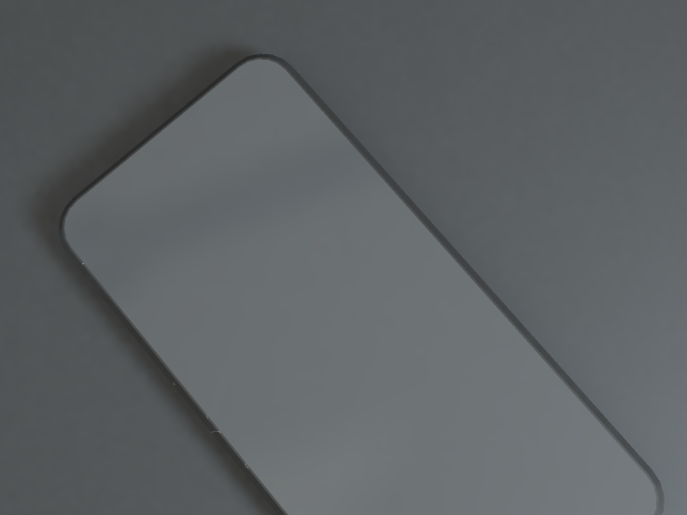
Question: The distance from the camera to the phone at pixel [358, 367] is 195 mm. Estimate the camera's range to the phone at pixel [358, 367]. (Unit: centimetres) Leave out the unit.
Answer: 19.5

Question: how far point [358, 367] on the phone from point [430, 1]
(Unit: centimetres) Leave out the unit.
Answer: 8.7

